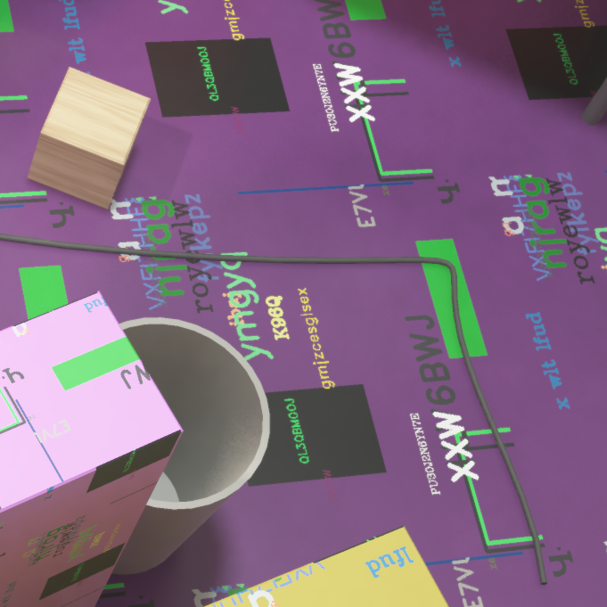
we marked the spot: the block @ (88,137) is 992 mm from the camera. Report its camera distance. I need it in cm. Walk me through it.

Distance from the camera ≈ 99.2 cm (as stated)
No estimate is needed, so the answer is 99.2 cm.
